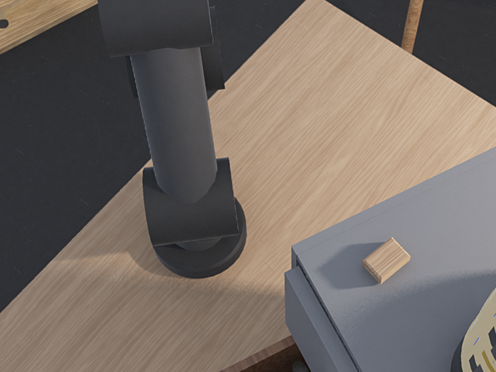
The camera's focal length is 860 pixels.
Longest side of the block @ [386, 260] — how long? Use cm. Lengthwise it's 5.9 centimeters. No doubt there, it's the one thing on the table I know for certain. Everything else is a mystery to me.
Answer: 5.9
